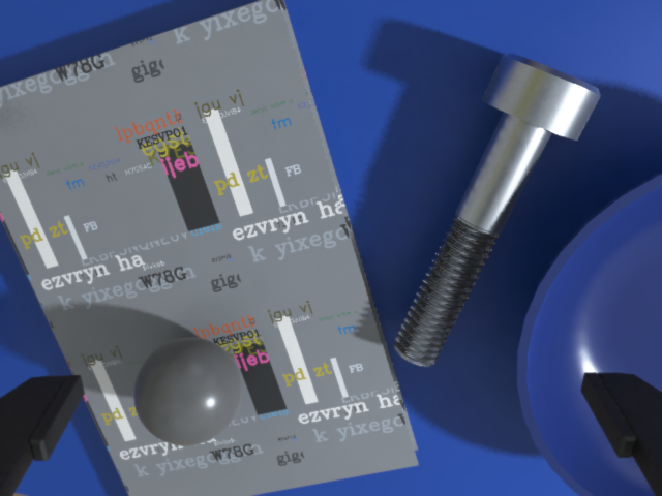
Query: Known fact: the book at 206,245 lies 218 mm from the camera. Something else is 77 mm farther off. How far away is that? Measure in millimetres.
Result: Going by the figure you gave, it's 295 mm.
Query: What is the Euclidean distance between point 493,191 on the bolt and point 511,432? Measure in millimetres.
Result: I get 103 mm.
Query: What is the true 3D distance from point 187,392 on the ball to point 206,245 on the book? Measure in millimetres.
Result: It comes to 50 mm.
